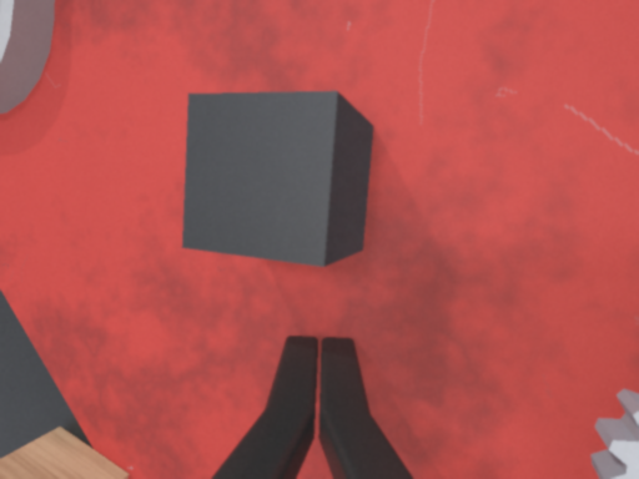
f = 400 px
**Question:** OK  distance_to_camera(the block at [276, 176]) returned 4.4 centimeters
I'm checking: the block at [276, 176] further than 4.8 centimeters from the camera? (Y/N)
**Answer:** N.

